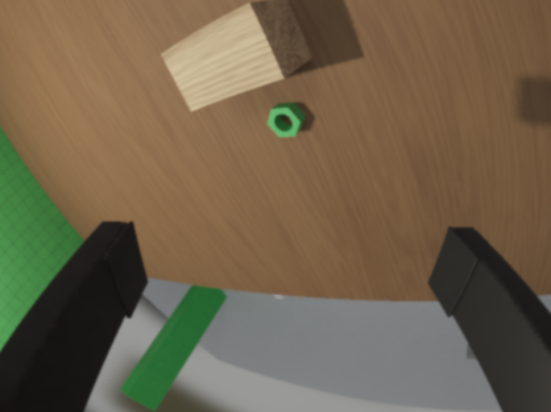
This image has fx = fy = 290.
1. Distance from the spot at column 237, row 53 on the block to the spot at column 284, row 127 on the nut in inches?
3.6 in
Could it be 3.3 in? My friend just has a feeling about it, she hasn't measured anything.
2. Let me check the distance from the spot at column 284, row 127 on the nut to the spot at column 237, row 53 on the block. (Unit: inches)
3.6 in
